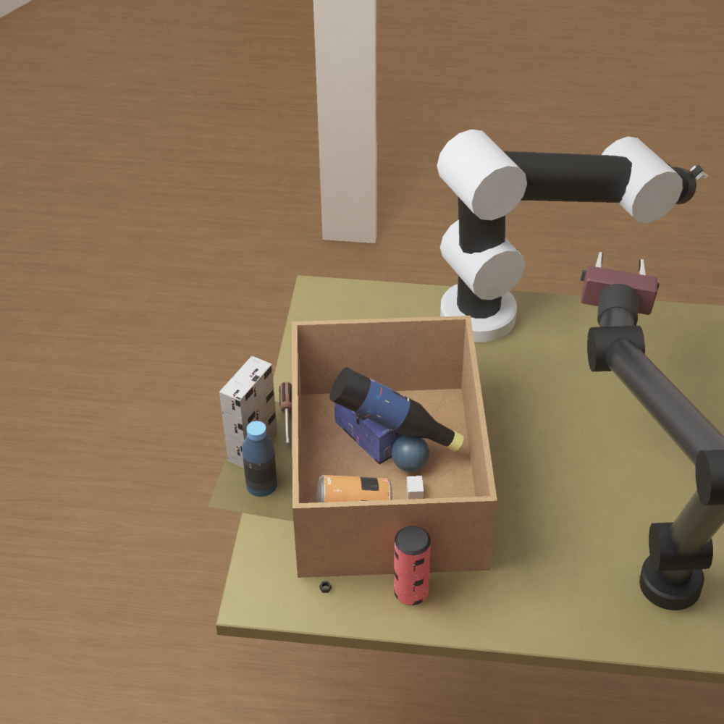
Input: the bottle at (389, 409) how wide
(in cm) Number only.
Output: 6
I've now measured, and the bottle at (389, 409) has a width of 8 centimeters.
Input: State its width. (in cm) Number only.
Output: 8
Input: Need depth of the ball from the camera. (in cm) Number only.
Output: 294
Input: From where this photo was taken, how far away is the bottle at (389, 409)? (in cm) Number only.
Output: 288
